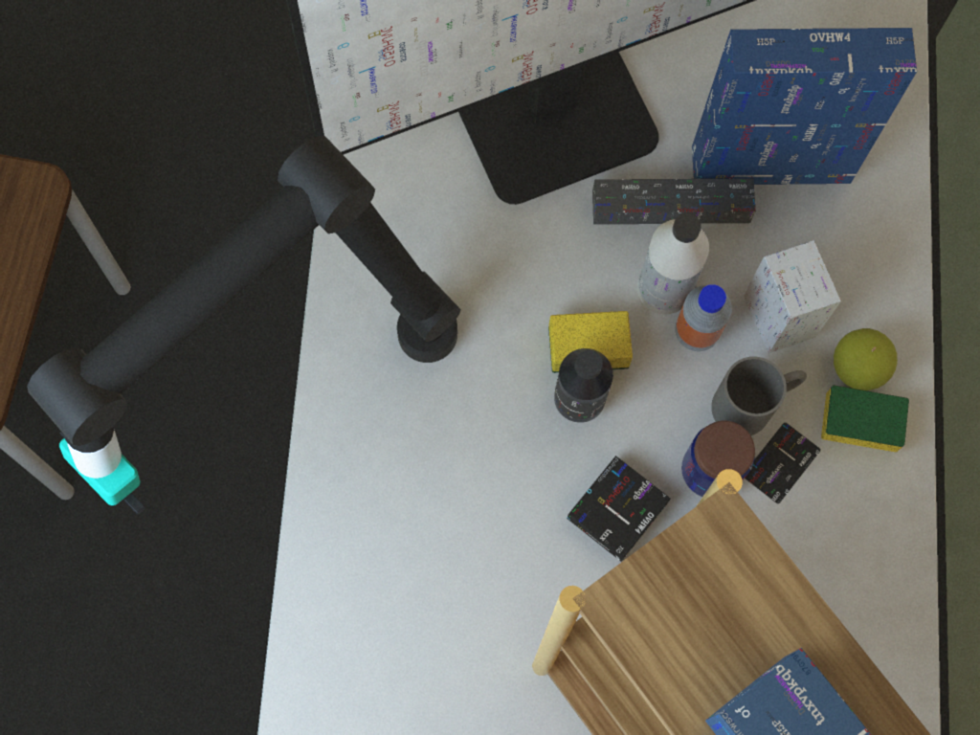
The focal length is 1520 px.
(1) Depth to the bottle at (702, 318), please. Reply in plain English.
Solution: Its depth is about 1.73m.
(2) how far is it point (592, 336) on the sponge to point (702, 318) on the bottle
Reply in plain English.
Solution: Just about 0.13m.
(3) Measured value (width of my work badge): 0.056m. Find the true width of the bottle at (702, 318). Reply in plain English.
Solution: Maybe 0.05m.
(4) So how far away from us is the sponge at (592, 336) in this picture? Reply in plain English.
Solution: 1.78m, roughly.
